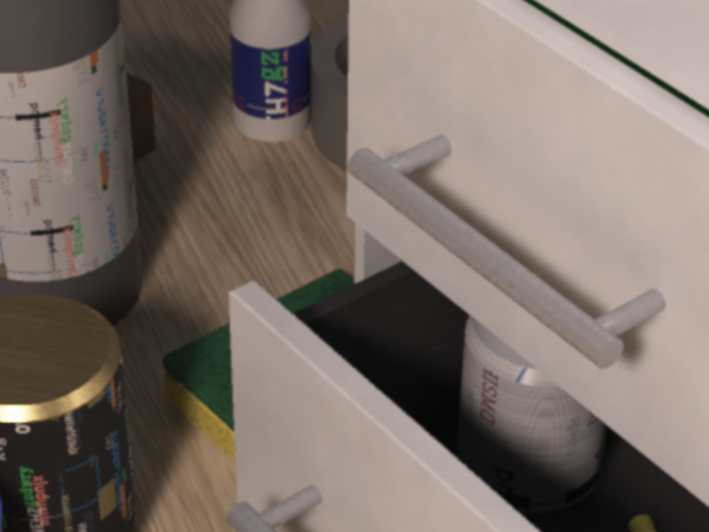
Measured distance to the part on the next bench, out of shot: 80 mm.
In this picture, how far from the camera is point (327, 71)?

Approximately 993 mm

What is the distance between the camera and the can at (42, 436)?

Approximately 705 mm

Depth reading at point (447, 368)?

Approximately 811 mm

